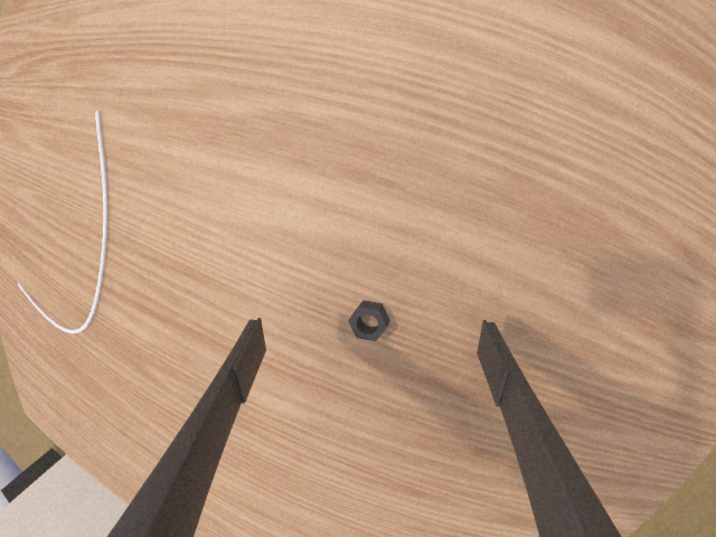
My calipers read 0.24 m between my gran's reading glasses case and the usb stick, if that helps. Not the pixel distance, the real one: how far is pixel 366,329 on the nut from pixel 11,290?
Around 0.393 m

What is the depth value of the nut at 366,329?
Around 0.174 m

